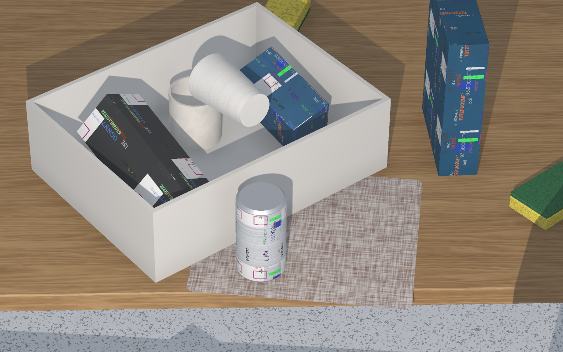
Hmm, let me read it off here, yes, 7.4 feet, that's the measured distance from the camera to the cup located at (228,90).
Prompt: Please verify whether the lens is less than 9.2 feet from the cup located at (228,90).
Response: yes

